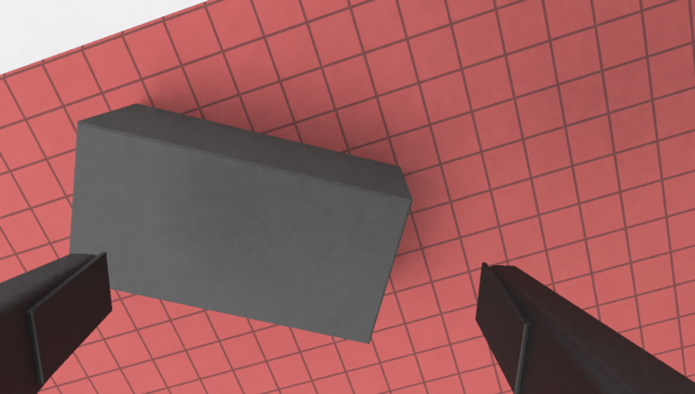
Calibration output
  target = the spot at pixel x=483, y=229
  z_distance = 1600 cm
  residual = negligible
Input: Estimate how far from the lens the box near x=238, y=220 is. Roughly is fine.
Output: ~15 cm
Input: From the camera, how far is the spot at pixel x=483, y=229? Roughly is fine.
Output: I think there's been a mix-up: it looks like 20 cm, not 1600 cm.
